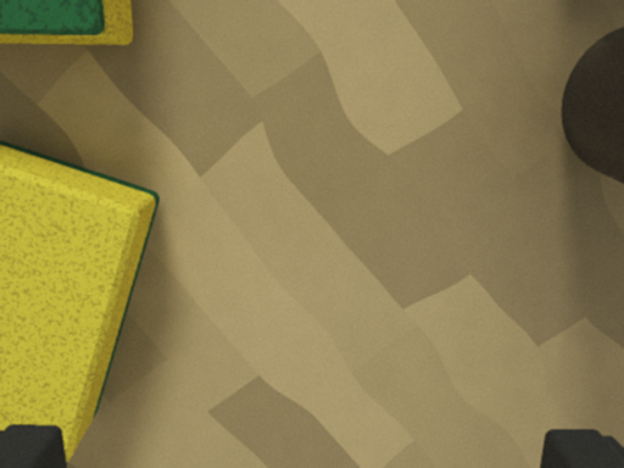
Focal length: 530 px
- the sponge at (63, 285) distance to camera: 6.8 inches
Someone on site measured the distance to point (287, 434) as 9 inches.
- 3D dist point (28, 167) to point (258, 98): 3.2 inches
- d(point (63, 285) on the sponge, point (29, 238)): 0.7 inches
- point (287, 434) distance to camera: 9 inches
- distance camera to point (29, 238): 6.6 inches
